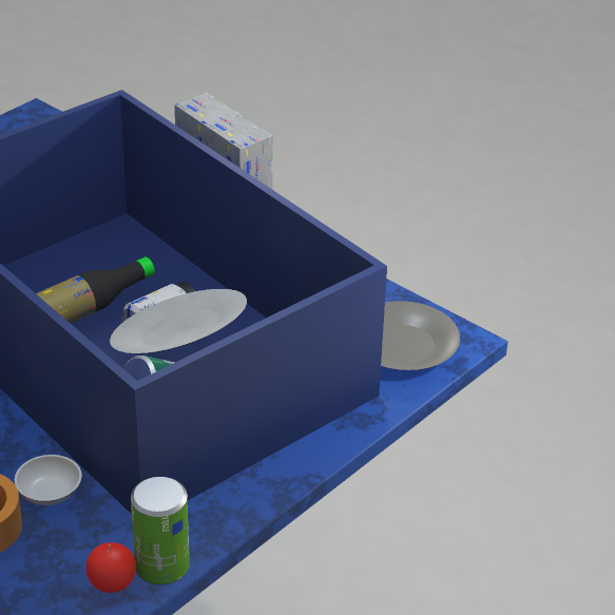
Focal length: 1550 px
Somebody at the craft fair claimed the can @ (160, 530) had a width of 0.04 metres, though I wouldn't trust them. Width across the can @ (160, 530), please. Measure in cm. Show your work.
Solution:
Distance from the camera ≈ 181.4 cm
Opposite edges: (133, 531), (187, 529)
Span in the image = sqrt((187 - 133)^2 + (531 - 529)^2) = 54 px
Real span = distance from the camera * span in the image / focal length = 181.4 * 54 / 1550 = 6.3 cm
